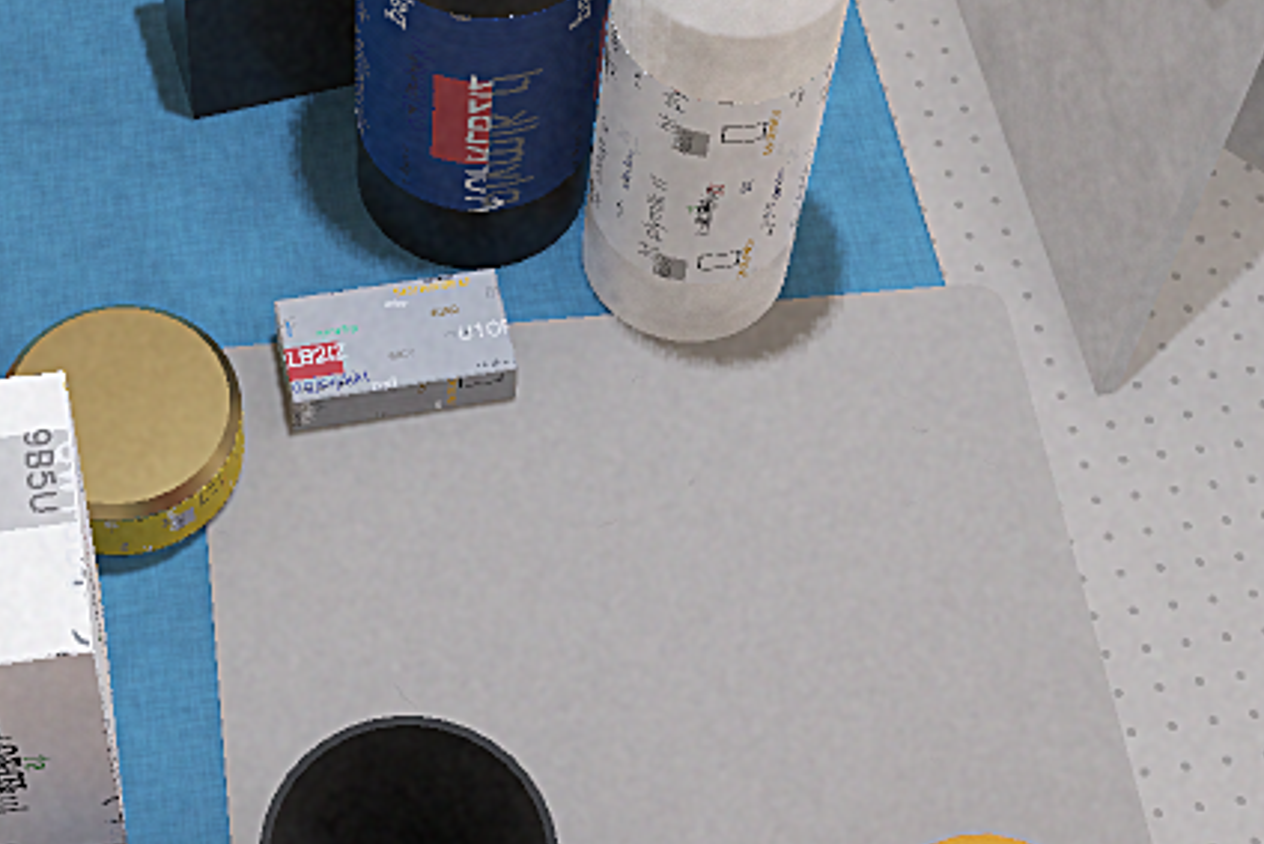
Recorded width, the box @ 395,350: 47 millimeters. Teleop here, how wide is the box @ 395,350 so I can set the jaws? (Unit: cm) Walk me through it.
Physical size = 4.7 cm, as given
No estimate is needed, so the answer is 4.7 cm.
